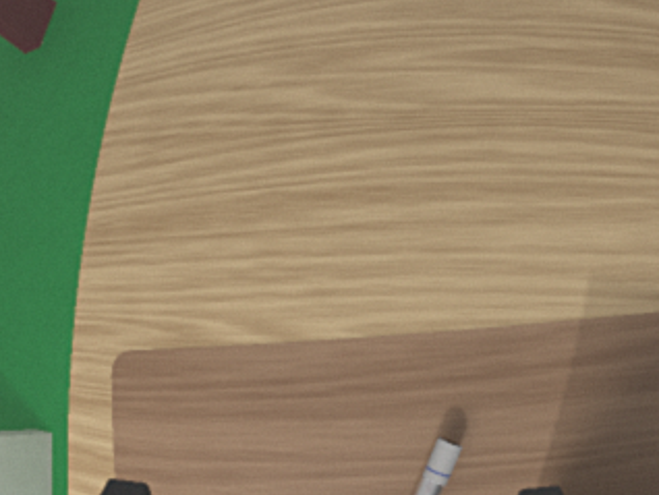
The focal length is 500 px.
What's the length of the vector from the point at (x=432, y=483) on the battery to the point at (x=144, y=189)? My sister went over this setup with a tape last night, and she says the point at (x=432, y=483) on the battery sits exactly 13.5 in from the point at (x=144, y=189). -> 13.5 in
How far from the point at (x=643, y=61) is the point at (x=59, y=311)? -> 76.4 in
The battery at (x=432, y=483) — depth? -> 11.4 in
